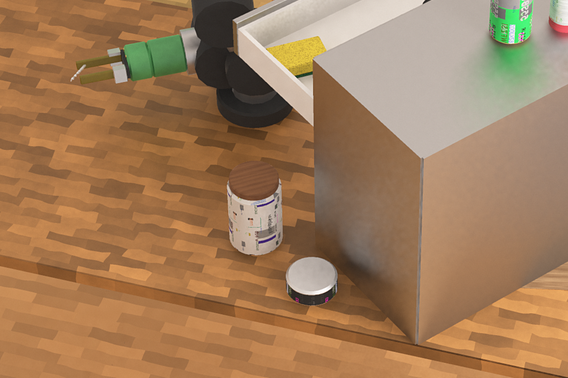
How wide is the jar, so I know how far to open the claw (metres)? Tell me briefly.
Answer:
The jar: about 0.09 m.
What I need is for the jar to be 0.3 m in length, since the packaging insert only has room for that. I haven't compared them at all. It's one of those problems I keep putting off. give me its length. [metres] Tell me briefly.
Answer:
Looks like 0.16 m.
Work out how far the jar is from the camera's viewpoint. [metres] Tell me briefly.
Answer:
Looks like 3.84 m.
